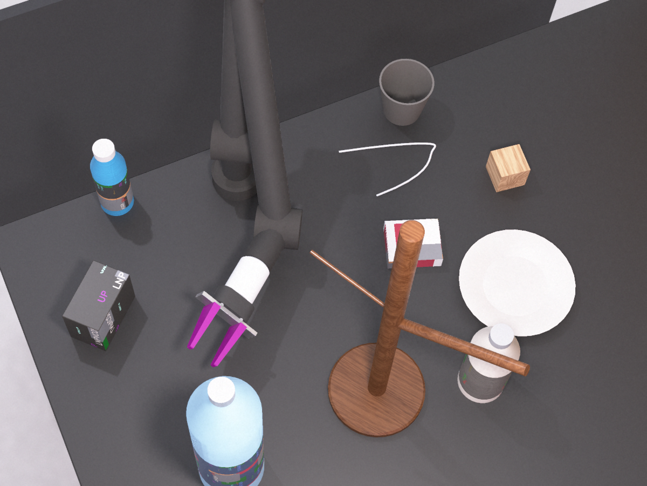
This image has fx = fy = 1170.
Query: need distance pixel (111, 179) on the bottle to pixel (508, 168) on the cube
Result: About 1.9 feet.
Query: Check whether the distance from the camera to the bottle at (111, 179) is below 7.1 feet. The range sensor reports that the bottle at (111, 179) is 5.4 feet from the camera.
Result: Yes.
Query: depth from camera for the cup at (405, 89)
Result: About 6 feet.
